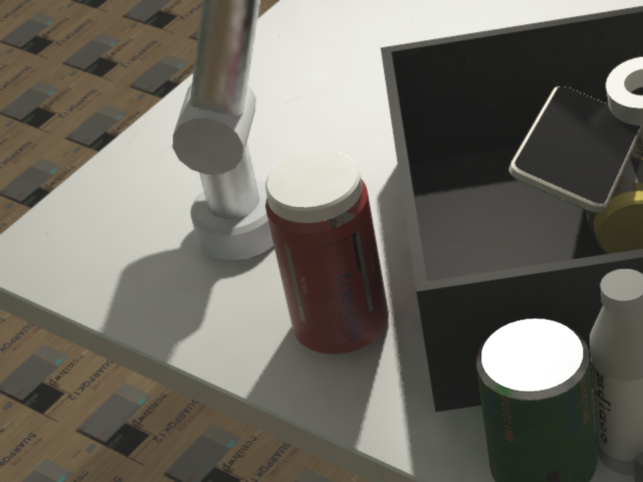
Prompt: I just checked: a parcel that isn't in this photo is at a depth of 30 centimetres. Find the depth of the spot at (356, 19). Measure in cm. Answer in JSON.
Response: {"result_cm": 166.2}

